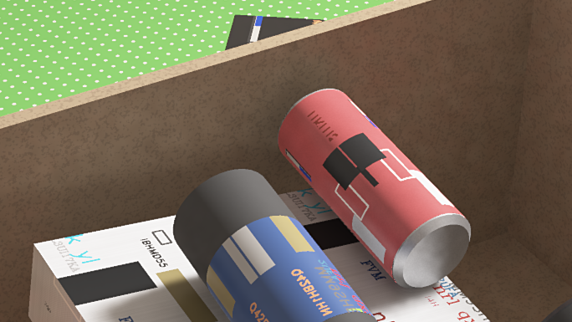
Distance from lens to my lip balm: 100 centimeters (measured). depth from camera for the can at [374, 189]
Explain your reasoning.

Actual span ≈ 13.9 cm
Opposite edges: (291, 106), (451, 271)
Span in the image = √((451 − 291)² + (271 − 106)²) = 230 px
Focal length ≈ 1520 px
Distance = focal length × actual span / span in the image = 1520 × 13.9 / 230 = 91.9 cm
